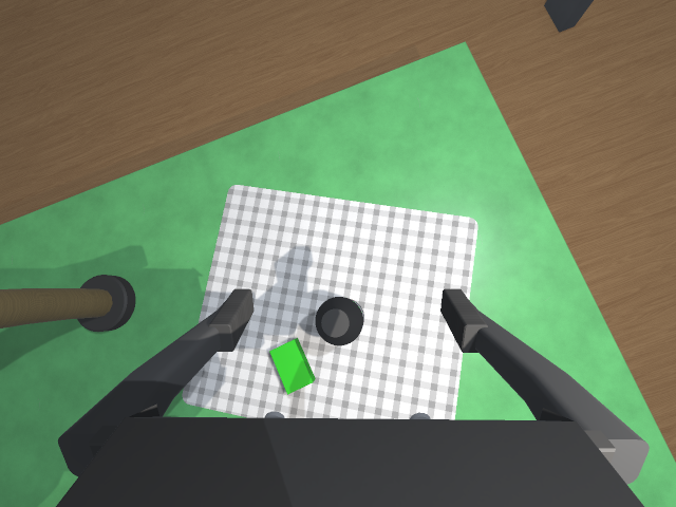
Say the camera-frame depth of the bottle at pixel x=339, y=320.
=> about 35.9 centimeters
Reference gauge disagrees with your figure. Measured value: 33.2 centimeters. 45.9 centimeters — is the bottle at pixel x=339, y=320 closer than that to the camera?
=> yes
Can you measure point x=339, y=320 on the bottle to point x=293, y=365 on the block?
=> about 15.2 centimeters
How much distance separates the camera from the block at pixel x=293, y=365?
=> about 44.4 centimeters
